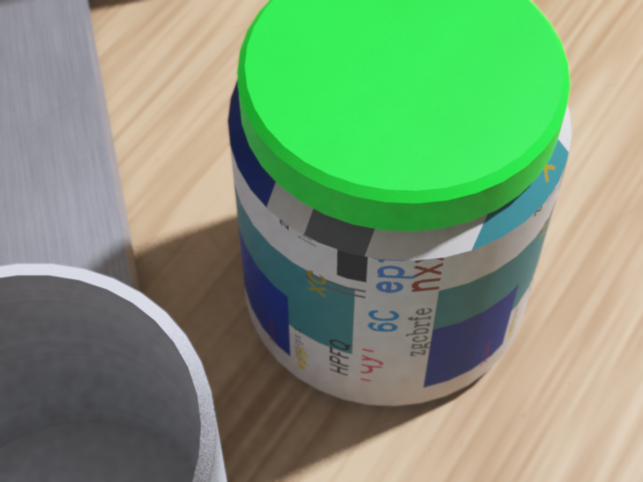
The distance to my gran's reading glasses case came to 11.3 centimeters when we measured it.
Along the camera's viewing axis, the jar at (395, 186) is 25.9 centimeters out.
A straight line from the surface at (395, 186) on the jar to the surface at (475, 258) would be 3.2 centimeters long.
